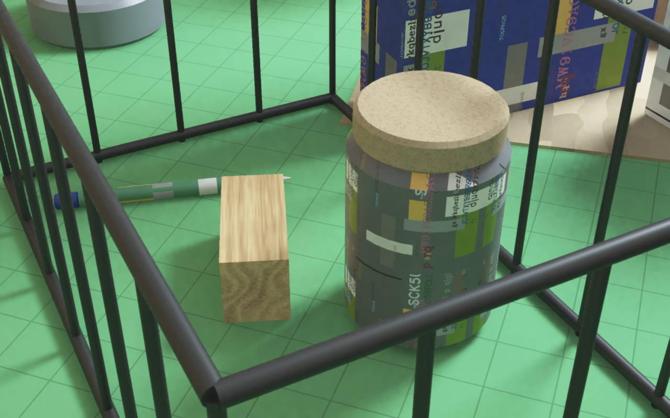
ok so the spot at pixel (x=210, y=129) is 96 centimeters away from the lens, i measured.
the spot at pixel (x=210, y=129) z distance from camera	96 centimeters
